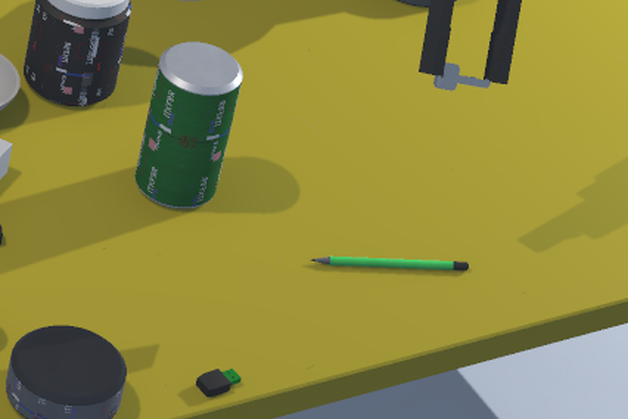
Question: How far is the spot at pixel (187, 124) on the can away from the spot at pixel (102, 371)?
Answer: 0.25 m.

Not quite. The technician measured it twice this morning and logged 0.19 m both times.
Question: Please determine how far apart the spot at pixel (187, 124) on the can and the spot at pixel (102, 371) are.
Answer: 0.19 m.

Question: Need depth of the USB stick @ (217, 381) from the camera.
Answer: 1.7 m.

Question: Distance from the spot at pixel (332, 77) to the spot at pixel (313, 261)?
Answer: 0.19 m.

